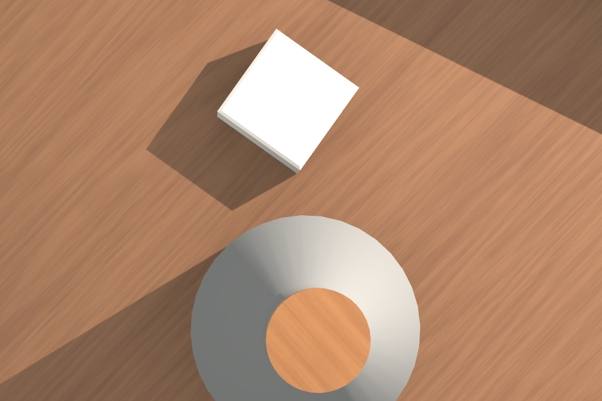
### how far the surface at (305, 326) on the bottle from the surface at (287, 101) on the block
274 mm

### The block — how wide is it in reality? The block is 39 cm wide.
I think there's been a mix-up: it looks like 39 mm, not 39 cm.

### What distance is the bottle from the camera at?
738 mm

